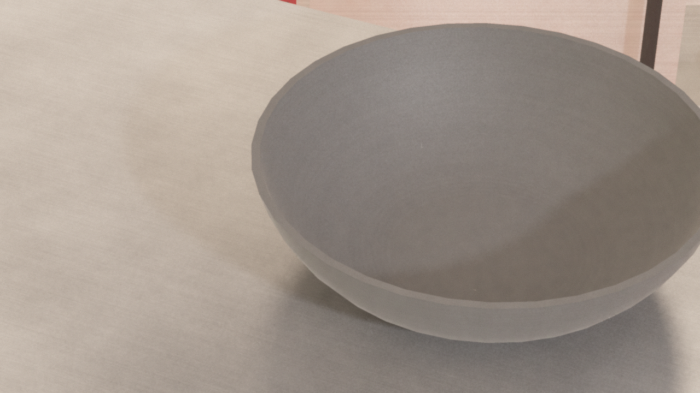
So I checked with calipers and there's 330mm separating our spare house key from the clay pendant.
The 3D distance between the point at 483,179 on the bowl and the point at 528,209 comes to 23mm.
